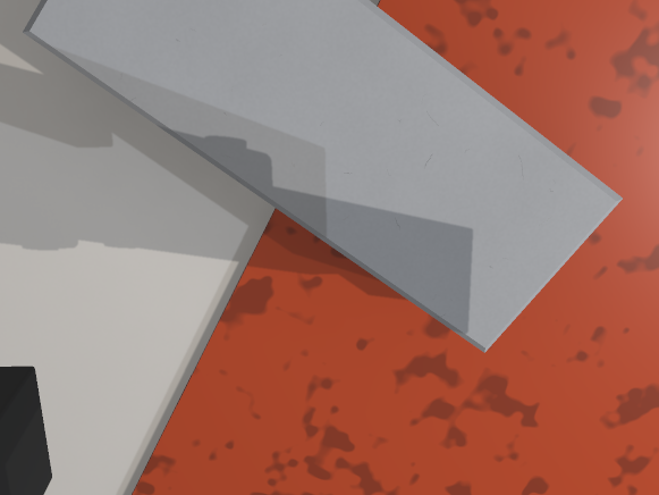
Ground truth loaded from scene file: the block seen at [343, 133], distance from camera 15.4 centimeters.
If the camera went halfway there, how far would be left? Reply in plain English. Going by the figure you gave, it's 7.7 centimeters.
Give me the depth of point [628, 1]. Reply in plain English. Depth: 17.5 centimeters.
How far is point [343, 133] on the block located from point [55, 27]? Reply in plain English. Straight line: 5.9 centimeters.
